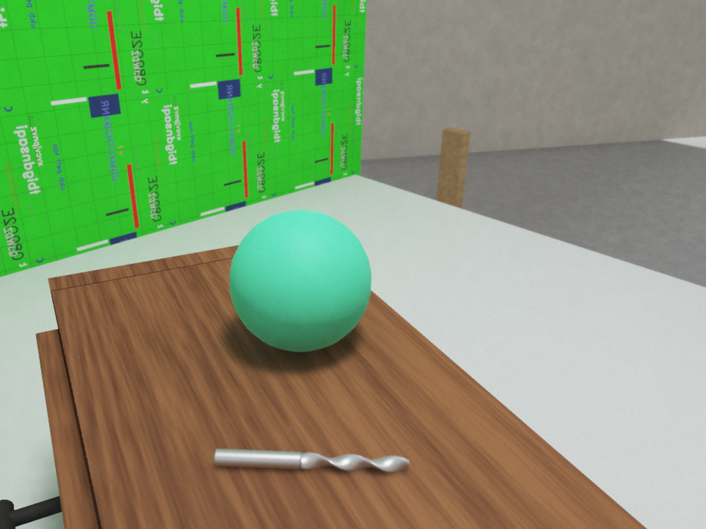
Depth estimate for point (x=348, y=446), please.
approx. 0.243 m
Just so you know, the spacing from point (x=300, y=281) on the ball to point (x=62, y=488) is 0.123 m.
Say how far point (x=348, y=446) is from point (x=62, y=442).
approx. 0.125 m
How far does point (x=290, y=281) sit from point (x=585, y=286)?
approx. 0.561 m
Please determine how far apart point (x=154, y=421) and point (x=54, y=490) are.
approx. 0.239 m
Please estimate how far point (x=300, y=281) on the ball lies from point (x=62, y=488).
0.123 m
